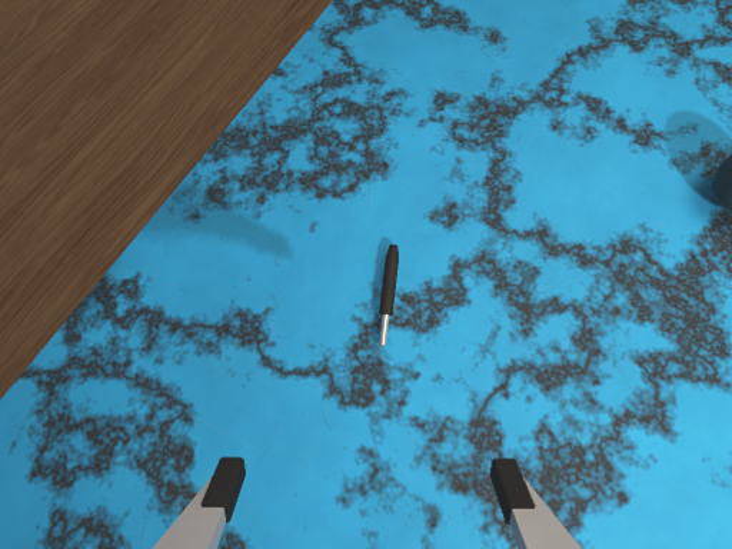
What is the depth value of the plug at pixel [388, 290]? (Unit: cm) Roughly 23.3 cm.
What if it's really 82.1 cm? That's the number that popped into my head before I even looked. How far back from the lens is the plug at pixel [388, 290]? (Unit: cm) It's roughly 23.3 cm from the lens.
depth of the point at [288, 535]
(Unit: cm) Depth: 20.3 cm.
